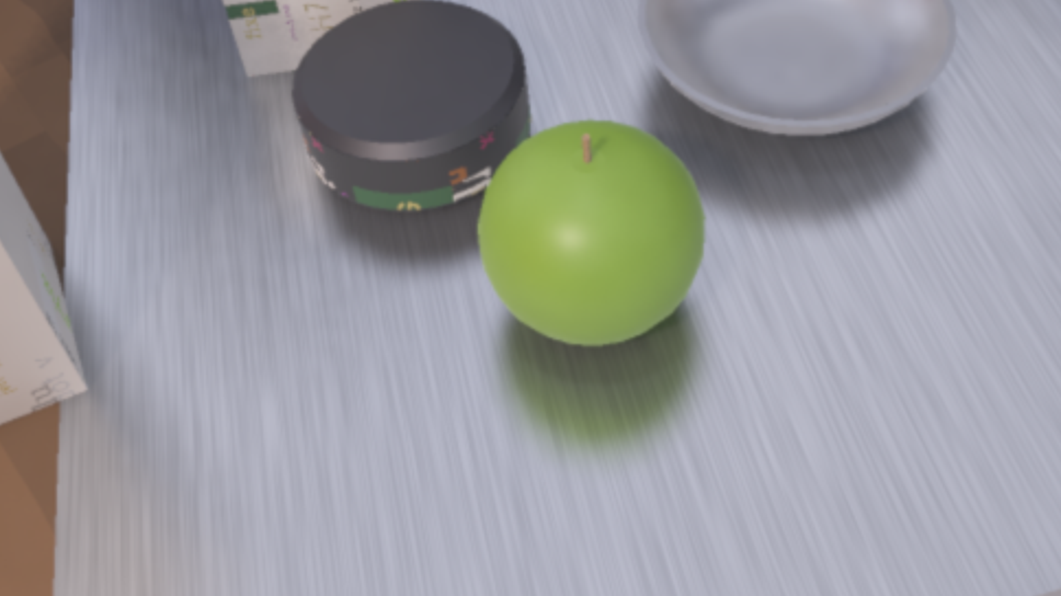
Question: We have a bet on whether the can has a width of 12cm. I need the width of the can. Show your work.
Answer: Depth ≈ 46.4 cm
Edges: (294, 105), (529, 105)
Span in pixels = 529 − 294 = 235 px
Focal length ≈ 1290 px
True span = depth × span in pixels / focal length = 46.4 × 235 / 1290 = 8.5 cm
